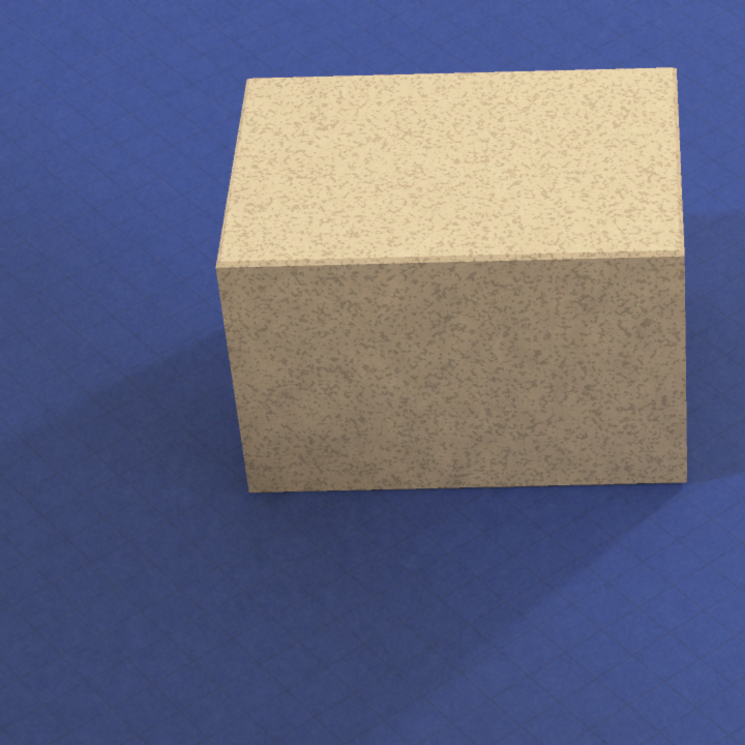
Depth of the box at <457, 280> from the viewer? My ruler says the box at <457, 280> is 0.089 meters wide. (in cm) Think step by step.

Actual span = 8.9 cm (given)
Edge pixels: (219, 285), (684, 274)
Span in pixels = √((684 − 219)² + (285 − 274)²) = 465 px
Focal length ≈ 2800 px
Depth = focal length × actual span ÷ span in pixels = 2800 × 8.9 ÷ 465 = 53.6 cm
